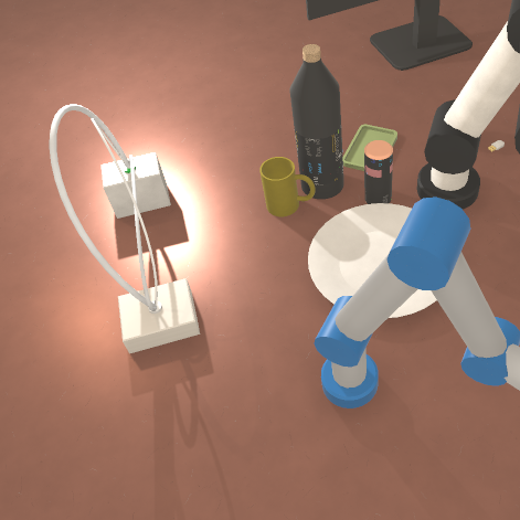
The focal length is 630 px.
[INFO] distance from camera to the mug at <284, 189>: 1180mm
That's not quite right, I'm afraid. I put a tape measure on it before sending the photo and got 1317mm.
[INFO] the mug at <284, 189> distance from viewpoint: 1317mm
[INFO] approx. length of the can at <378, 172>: 137mm
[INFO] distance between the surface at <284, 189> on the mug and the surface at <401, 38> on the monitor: 729mm
